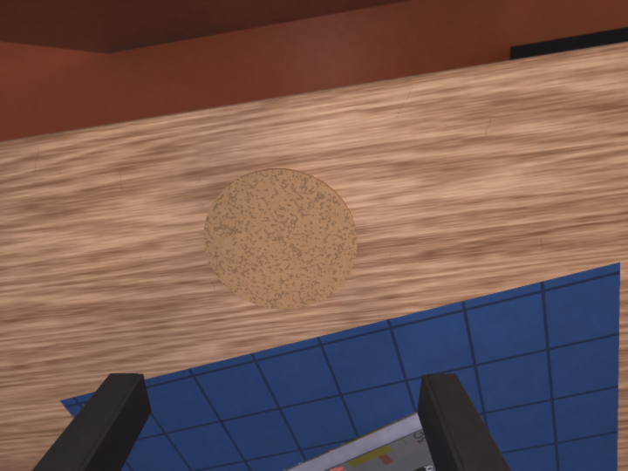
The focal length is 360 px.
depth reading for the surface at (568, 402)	27 cm
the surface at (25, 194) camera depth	22 cm
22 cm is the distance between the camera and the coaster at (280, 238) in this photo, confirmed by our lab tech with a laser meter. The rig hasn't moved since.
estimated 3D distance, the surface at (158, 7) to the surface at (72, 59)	57 cm
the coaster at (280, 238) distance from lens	22 cm
